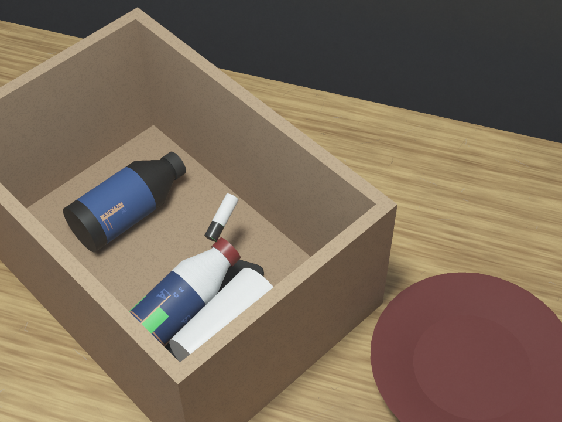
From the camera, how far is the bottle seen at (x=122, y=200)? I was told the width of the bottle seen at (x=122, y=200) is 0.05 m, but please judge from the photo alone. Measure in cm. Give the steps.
True size ≈ 5.7 cm
Edges: (113, 175), (142, 218)
Size in pixels = √((142 − 113)² + (218 − 175)²) = 52 px
Focal length ≈ 920 px
Depth = focal length × true size / size in pixels = 920 × 5.7 / 52 = 100.8 cm
